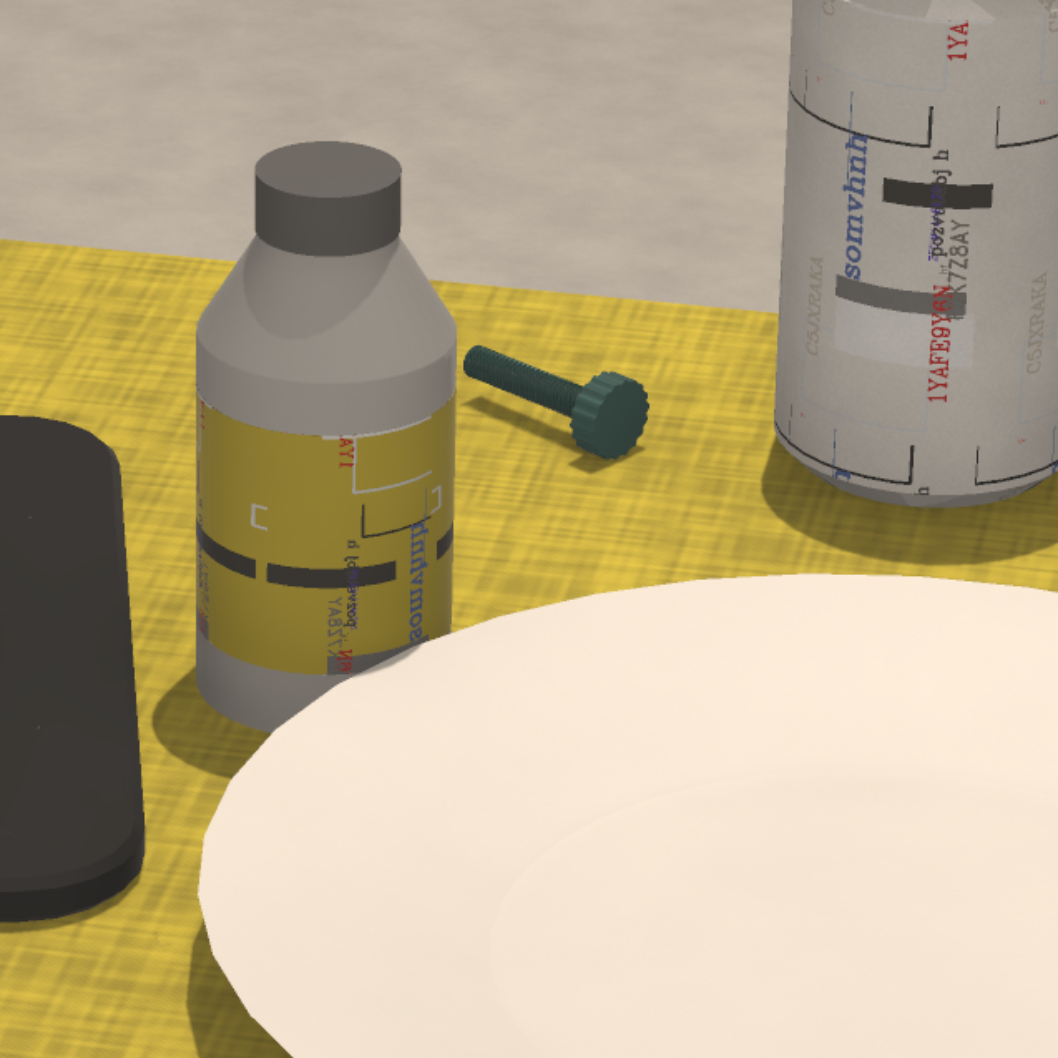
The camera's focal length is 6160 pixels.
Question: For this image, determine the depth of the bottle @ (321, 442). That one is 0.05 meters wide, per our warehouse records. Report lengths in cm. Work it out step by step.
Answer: Physical span = 5.0 cm (from the question)
Edges: (196, 436), (454, 436)
Span in pixels = 454 − 196 = 258 px
Distance = focal length × physical span ÷ span in pixels = 6160 × 5.0 ÷ 258 = 119.4 cm
